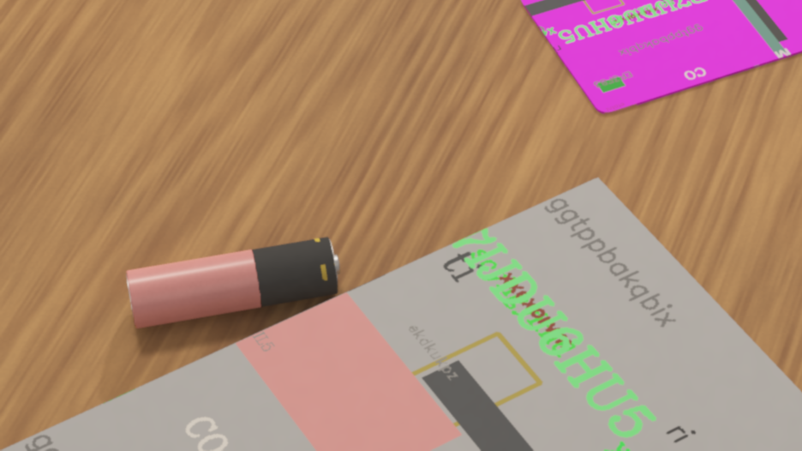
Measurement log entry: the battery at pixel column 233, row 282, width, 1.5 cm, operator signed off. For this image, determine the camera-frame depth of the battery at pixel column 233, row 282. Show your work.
True size ~ 1.5 cm (from the question)
Opposite edges: (229, 253), (239, 310)
Apparent size = sqrt((239 - 229)**2 + (310 - 253)**2) = 58 px
Focal length ~ 2610 px
Distance = focal length * true size / apparent size = 2610 * 1.5 / 58 = 67.5 cm
